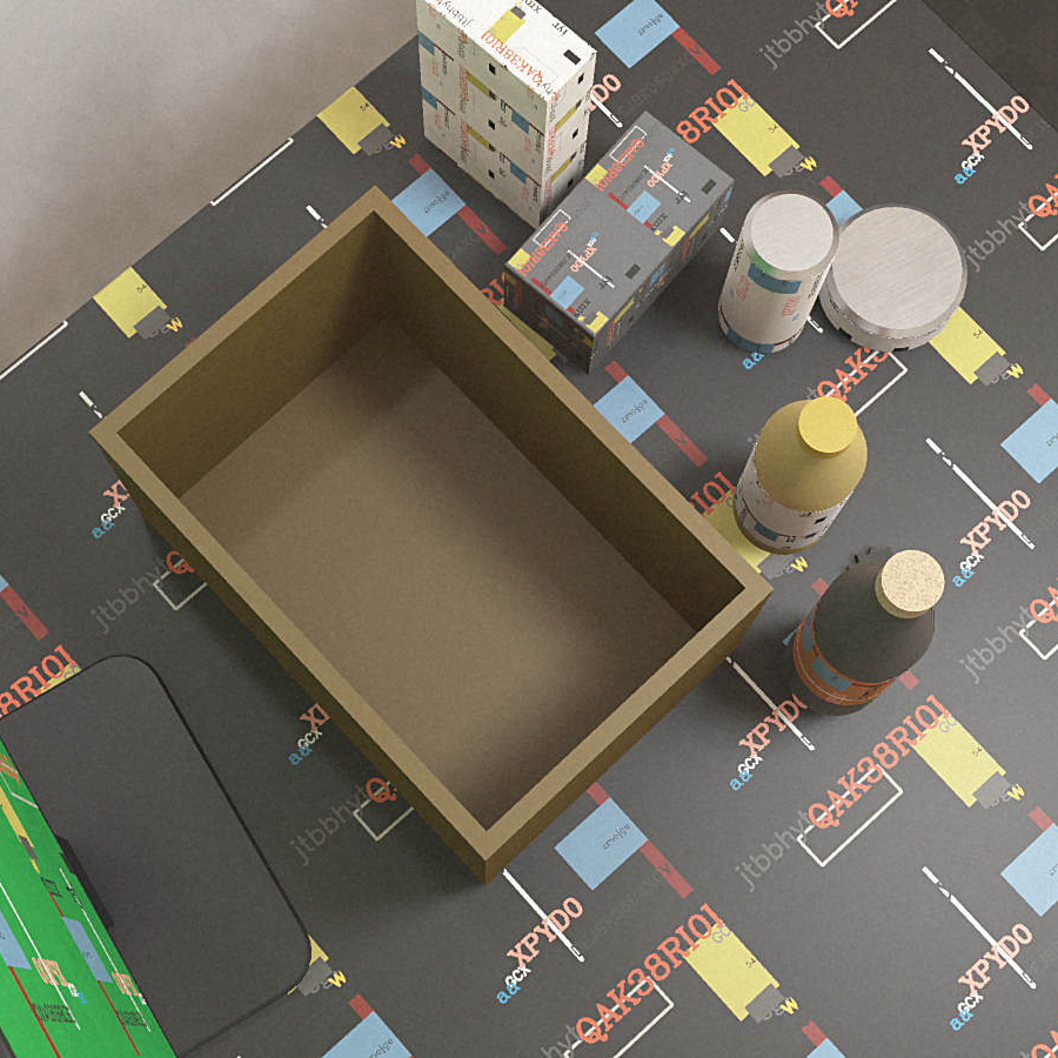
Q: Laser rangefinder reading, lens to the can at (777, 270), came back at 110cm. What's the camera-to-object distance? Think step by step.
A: Depth ≈ 110.0 cm (from the question)
Answer: 110.0 cm
